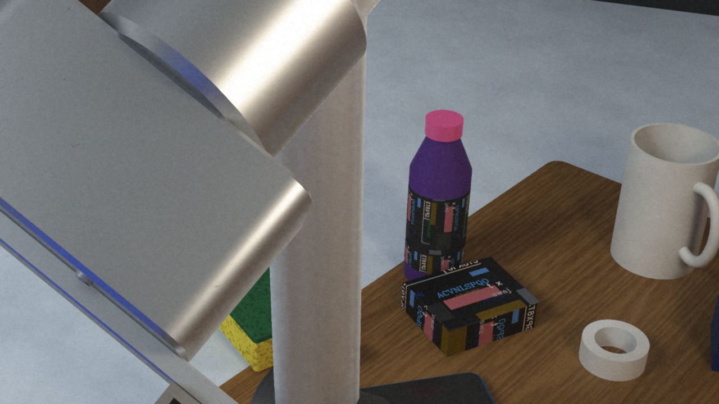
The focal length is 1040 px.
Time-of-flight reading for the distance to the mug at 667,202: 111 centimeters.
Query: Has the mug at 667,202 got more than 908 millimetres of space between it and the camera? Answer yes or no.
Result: Yes
